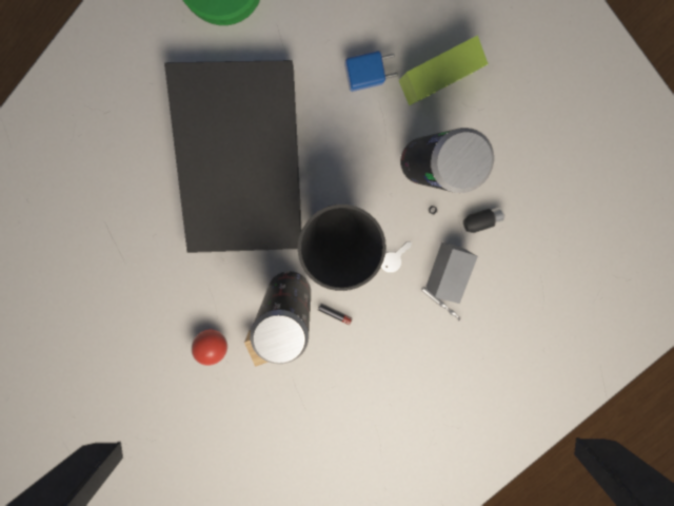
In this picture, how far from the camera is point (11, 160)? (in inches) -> 16.9 inches
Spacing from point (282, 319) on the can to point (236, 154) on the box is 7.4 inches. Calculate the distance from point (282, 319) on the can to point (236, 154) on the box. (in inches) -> 7.4 inches
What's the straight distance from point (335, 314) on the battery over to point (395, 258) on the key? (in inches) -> 4 inches
